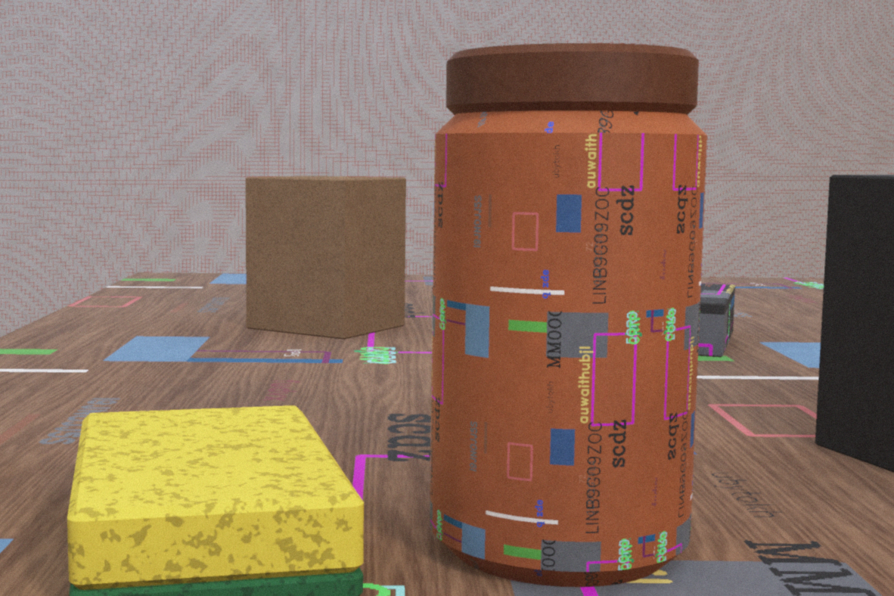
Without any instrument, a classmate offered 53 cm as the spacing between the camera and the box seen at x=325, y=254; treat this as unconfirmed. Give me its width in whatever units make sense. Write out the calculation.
Distance from the camera ≈ 68.5 cm
Opposite edges: (246, 257), (405, 257)
Apparent size = 405 - 246 = 159 px
Focal length ≈ 1170 px
Real size = distance from the camera * apparent size / focal length = 68.5 * 159 / 1170 = 9.3 cm
